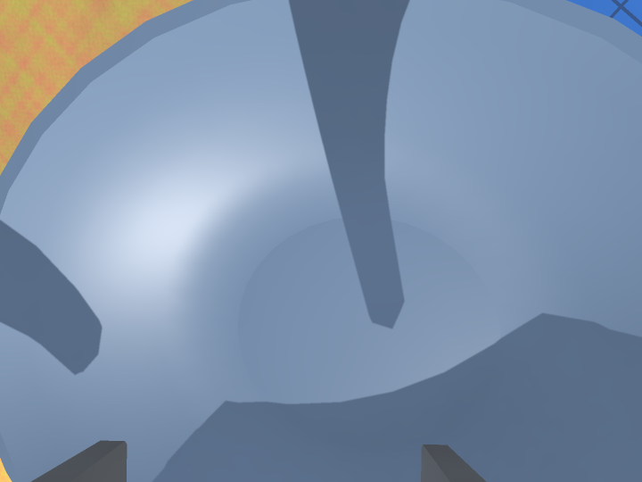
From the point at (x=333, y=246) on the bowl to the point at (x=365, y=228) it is 1 cm.
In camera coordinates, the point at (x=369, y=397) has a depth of 14.9 cm.
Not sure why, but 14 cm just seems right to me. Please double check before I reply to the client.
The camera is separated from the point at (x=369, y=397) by 14.9 cm.
